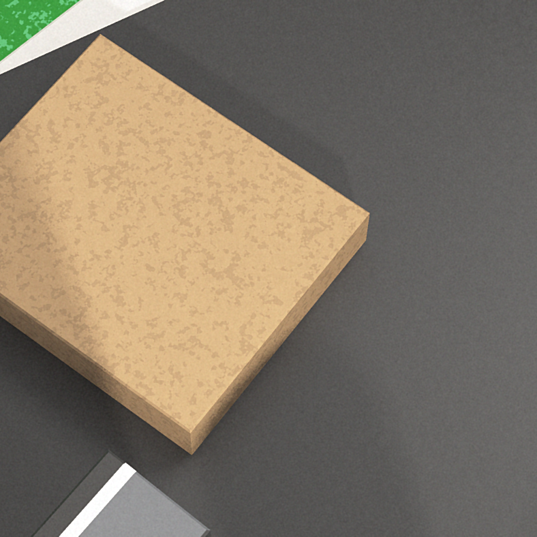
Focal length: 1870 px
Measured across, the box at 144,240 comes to 13.7 cm.
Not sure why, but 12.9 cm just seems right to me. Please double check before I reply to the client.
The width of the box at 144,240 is 13.7 cm.
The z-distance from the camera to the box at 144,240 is 72 cm.
